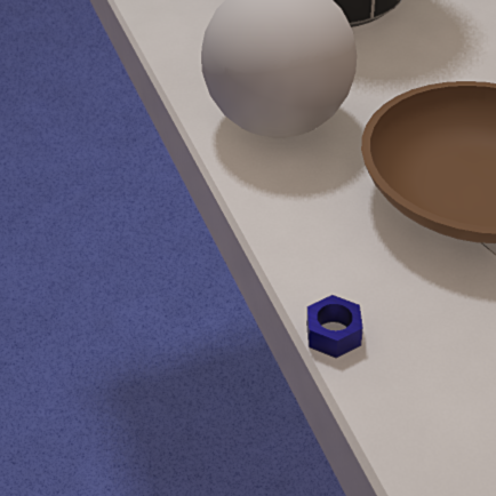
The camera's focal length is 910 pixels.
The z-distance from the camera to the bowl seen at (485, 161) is 0.33 m.
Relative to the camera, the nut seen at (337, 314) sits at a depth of 0.279 m.
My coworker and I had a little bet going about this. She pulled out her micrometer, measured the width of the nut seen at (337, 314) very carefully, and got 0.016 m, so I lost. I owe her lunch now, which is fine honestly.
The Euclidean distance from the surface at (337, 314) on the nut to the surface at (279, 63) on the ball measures 0.086 m.
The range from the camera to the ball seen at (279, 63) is 0.296 m.
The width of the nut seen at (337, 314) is 0.016 m.
